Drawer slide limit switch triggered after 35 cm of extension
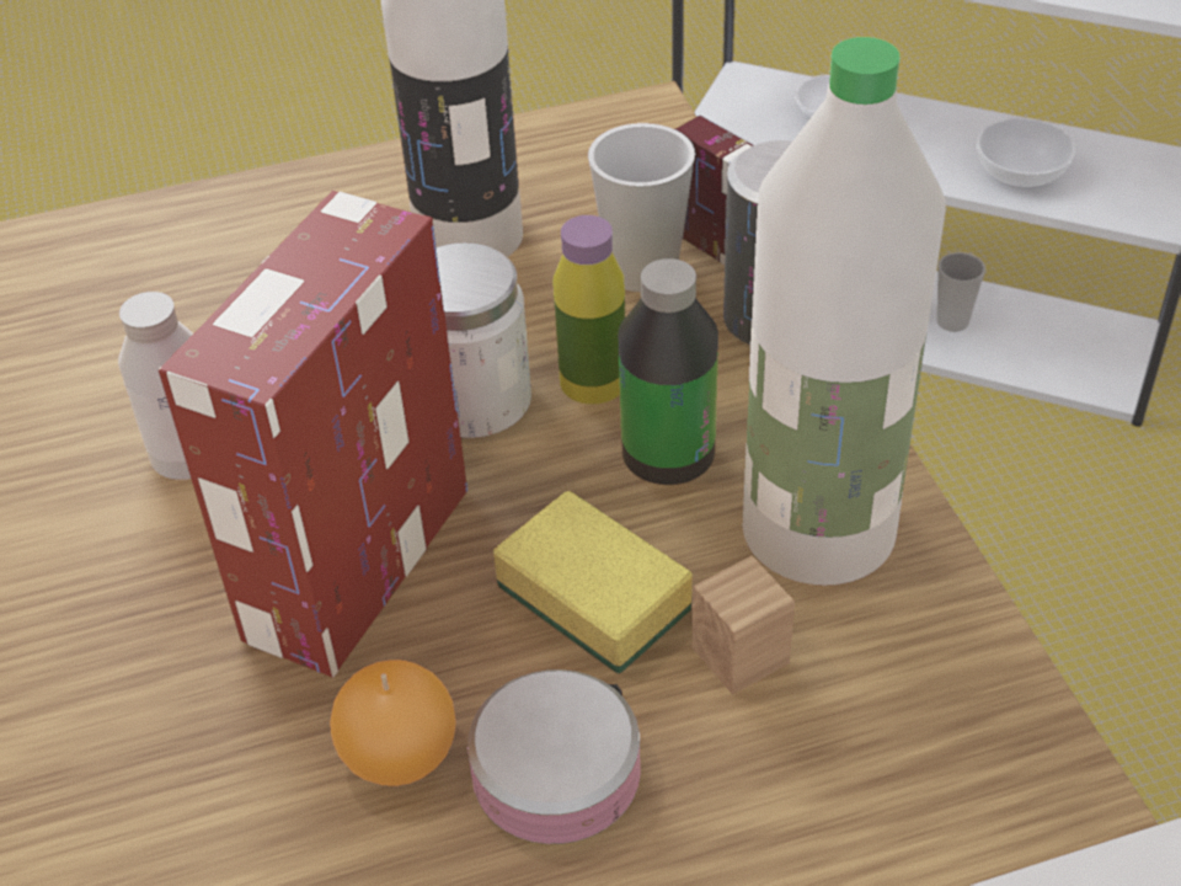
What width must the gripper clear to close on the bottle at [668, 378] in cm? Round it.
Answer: about 5 cm
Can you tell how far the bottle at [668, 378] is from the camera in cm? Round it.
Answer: about 90 cm
